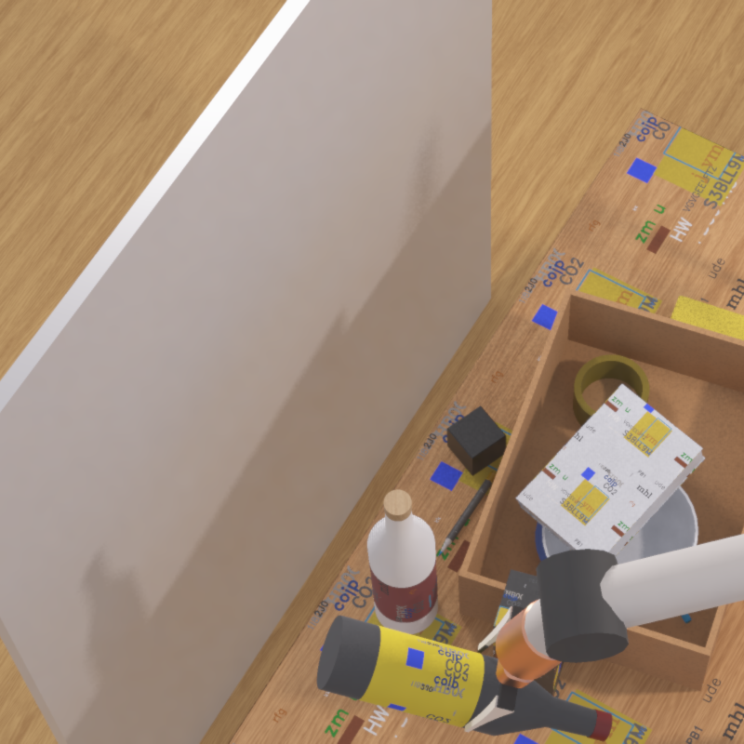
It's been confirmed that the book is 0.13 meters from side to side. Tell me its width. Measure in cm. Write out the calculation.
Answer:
True size: about 13.0 cm (from the question)
There's nothing to calculate: the width is 13.0 cm.
